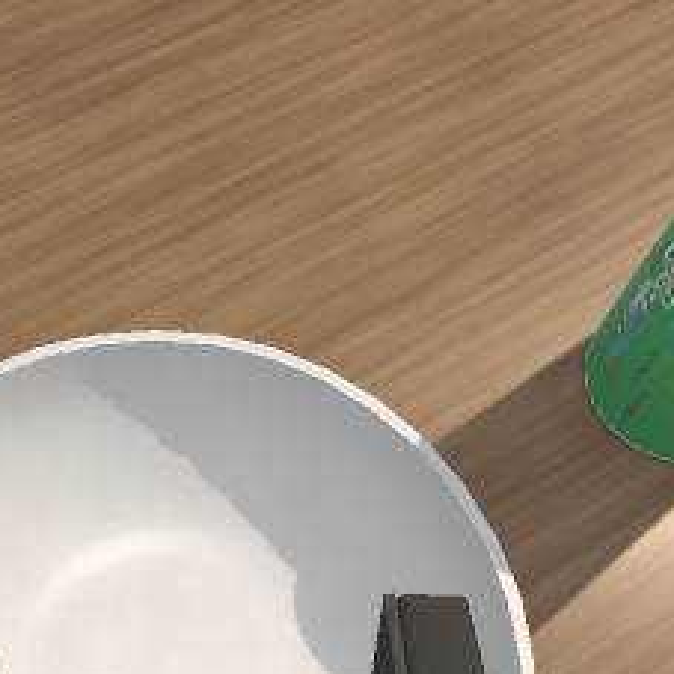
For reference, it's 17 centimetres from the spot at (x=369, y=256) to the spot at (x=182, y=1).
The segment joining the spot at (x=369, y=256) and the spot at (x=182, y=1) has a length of 17 centimetres.
